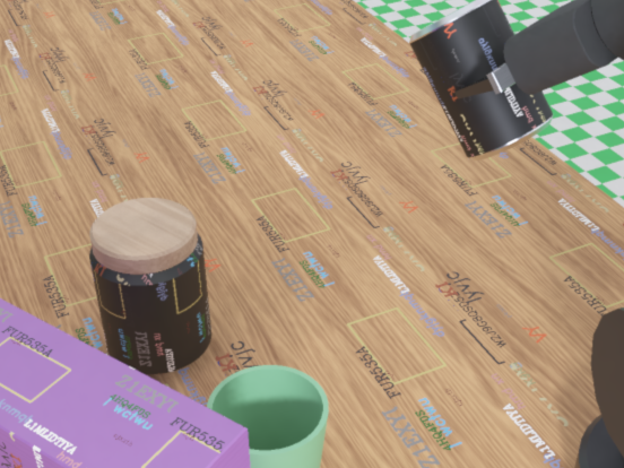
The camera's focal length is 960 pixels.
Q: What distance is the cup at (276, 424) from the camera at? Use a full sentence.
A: Measured from the camera, the cup at (276, 424) is 55.8 centimeters away.
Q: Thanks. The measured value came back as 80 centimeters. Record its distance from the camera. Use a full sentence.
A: The camera sees the cup at (276, 424) at a depth of 80 centimeters.
